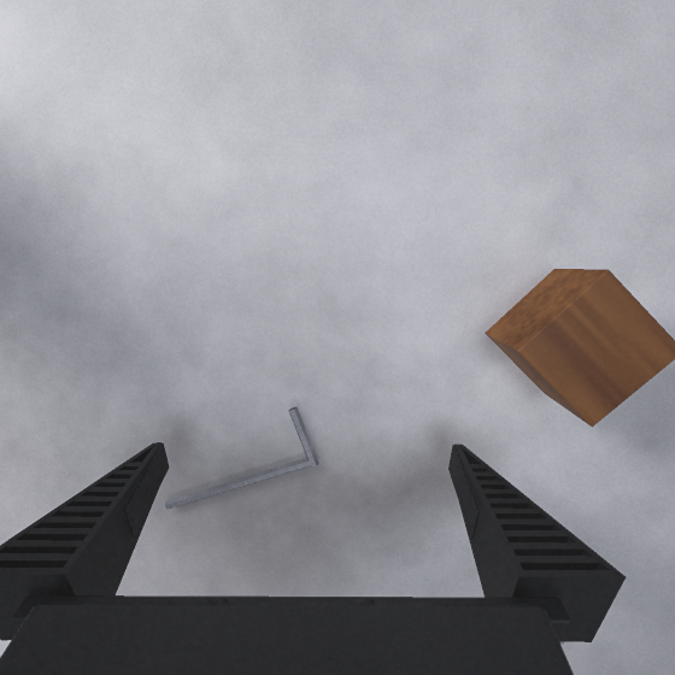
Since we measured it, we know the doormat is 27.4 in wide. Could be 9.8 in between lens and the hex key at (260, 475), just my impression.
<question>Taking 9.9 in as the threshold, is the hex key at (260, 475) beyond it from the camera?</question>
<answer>no</answer>
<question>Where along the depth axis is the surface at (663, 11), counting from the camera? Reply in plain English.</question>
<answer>Somewhere near 5.8 in.</answer>
